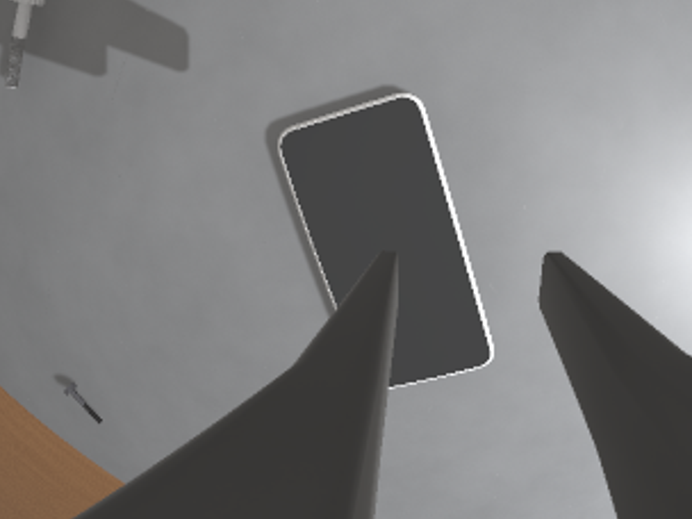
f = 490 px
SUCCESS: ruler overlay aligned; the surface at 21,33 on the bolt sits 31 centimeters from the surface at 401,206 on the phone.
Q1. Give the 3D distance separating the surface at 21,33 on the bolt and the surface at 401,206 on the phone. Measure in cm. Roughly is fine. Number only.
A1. 31

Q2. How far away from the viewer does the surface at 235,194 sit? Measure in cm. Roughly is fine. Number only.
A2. 32

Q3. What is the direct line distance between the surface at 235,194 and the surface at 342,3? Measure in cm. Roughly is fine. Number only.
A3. 14

